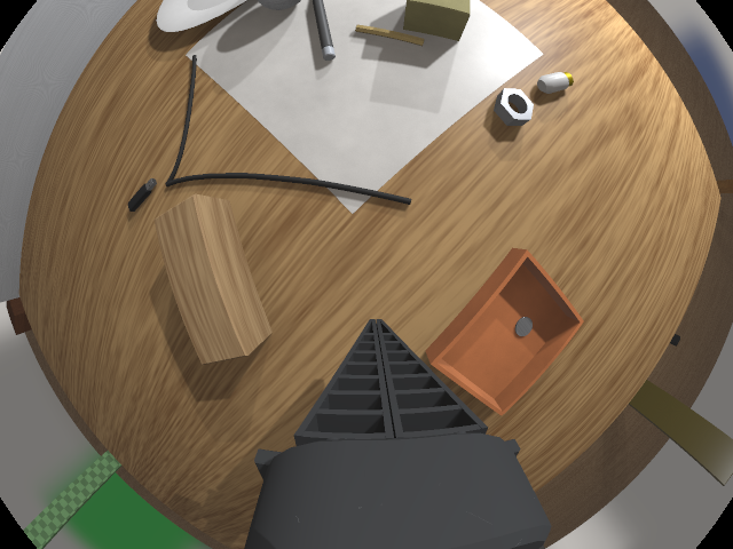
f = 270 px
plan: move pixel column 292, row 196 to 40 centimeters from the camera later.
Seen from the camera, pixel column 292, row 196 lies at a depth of 21.5 centimeters.
